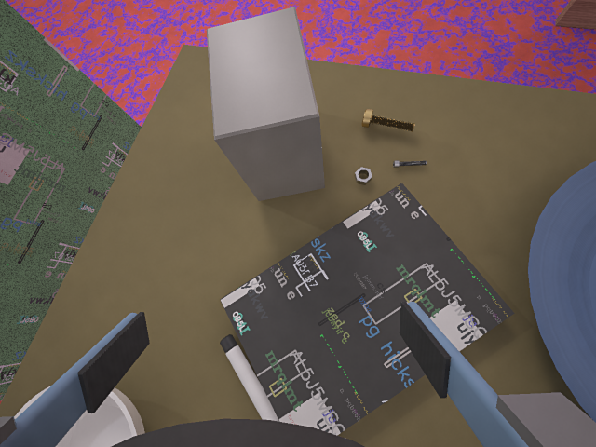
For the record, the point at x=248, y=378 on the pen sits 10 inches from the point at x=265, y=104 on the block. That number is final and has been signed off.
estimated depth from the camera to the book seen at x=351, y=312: 11 inches
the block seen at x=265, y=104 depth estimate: 8 inches
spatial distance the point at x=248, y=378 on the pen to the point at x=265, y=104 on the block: 10 inches
